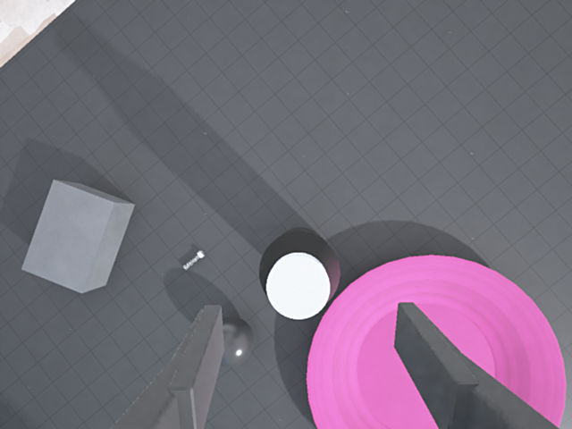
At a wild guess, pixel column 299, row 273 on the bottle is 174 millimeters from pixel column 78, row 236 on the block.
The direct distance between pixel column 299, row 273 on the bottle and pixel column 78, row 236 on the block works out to 211 millimeters.
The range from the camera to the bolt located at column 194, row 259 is 274 millimeters.
